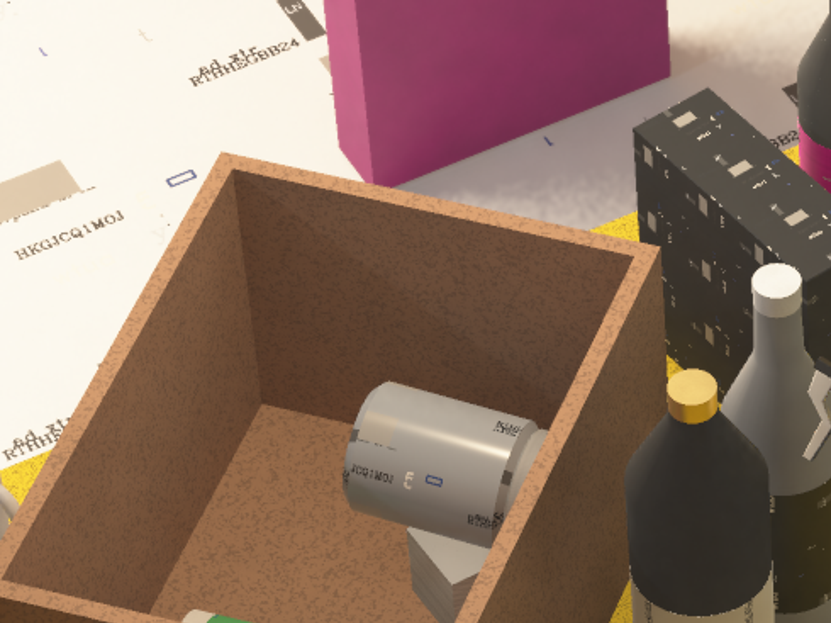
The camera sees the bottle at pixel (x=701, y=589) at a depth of 12 ft.
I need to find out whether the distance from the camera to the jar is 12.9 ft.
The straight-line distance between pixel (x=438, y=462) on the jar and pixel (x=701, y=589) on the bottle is 0.7 ft.
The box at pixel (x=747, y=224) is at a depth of 12.6 ft.
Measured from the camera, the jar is 12.4 ft away.
